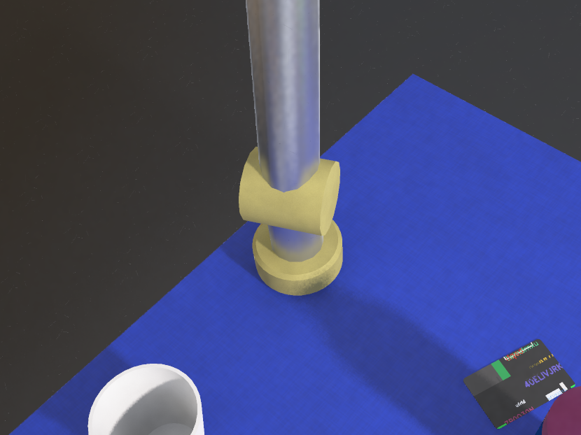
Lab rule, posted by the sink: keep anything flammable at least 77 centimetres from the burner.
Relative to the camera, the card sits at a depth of 63.7 centimetres.
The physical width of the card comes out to 5.2 centimetres.
